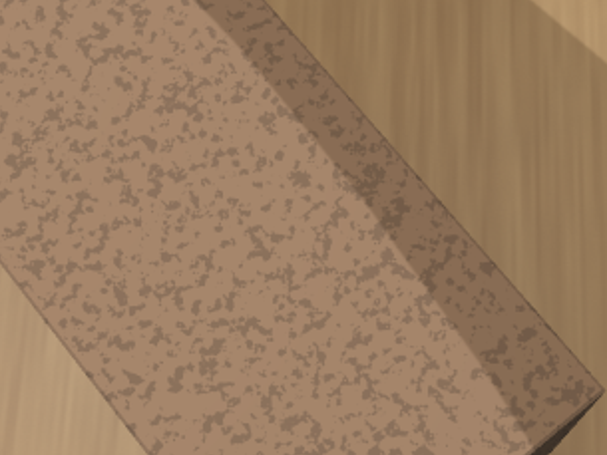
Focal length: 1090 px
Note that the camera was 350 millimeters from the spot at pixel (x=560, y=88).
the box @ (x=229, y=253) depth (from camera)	240 millimeters.
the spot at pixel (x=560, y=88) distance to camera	350 millimeters.
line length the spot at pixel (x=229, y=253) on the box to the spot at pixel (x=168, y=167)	24 millimeters.
